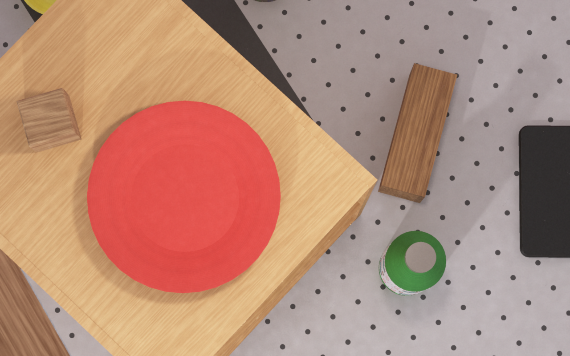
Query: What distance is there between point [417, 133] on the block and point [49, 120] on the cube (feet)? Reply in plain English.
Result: Close to 1.5 feet.
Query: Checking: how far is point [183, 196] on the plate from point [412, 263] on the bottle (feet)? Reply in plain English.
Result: 0.9 feet
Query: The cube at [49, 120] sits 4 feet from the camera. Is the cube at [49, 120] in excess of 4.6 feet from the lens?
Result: Nope.
